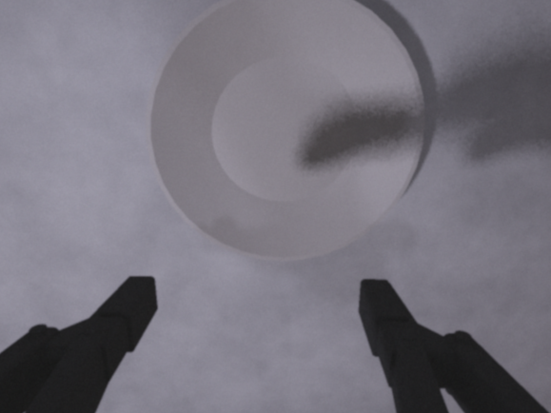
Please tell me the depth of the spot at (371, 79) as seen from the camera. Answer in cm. About 23.4 centimetres
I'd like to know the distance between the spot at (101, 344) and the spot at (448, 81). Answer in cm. About 24.2 centimetres
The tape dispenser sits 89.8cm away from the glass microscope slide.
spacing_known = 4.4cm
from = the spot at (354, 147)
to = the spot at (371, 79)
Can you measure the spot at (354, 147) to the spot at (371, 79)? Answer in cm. 4.4 centimetres
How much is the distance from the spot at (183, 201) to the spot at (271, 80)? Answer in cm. About 9.3 centimetres
